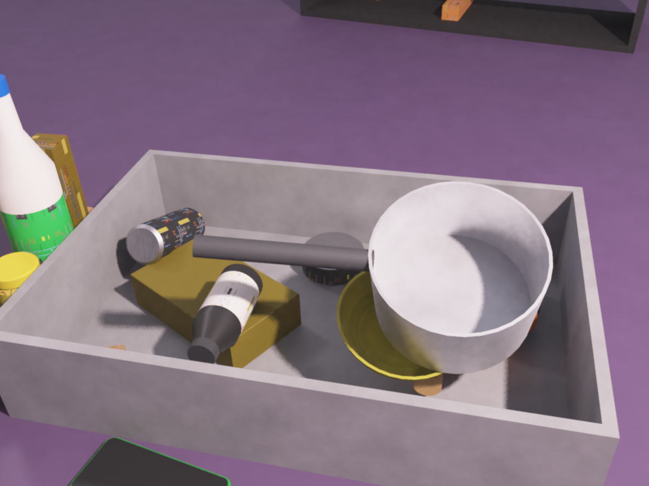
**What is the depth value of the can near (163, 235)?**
~85.3 centimeters

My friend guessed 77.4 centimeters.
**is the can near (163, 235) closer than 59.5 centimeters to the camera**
no

